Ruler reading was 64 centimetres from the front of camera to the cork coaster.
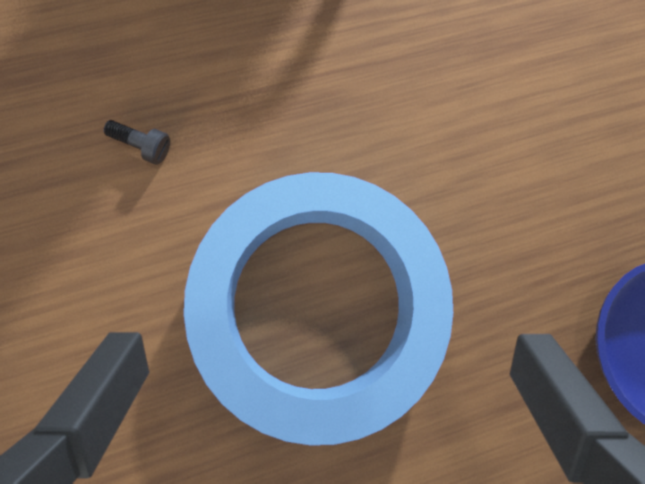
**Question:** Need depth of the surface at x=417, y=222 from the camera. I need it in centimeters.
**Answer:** 18.4 centimetres.

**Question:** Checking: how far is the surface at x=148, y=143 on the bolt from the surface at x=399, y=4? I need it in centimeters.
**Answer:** 14.8 centimetres.

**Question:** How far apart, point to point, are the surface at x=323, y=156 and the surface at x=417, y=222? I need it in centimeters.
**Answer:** 5.9 centimetres.

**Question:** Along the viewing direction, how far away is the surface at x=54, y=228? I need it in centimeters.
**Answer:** 19.5 centimetres.

